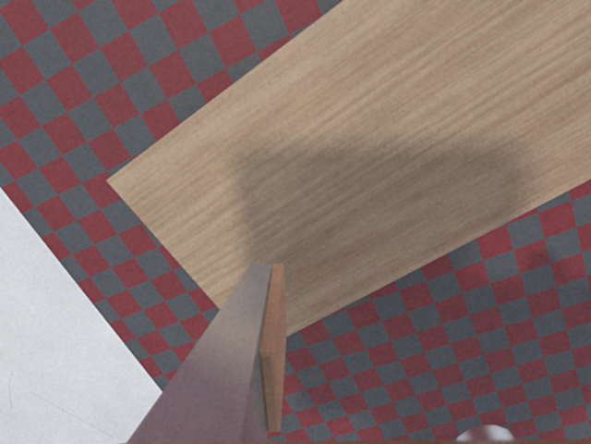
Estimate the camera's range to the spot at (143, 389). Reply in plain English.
Relative to the camera, the spot at (143, 389) sits at a depth of 16.4 cm.

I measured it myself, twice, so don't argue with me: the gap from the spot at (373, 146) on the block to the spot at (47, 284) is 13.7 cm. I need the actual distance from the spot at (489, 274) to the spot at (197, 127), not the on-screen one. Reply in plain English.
The vector from the spot at (489, 274) to the spot at (197, 127) has a length of 11.4 cm.

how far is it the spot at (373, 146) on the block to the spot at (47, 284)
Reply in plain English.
The direct distance between the spot at (373, 146) on the block and the spot at (47, 284) works out to 13.7 cm.

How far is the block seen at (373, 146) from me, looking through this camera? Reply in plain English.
The distance from the camera to the block seen at (373, 146) is 7.8 cm.

